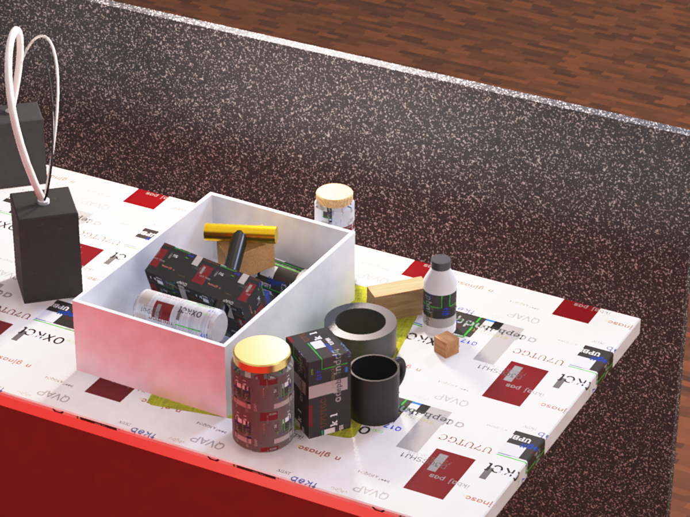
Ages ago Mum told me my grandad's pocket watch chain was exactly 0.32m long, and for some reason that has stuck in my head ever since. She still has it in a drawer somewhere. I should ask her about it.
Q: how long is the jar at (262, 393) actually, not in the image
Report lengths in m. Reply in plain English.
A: Maybe 0.16m.
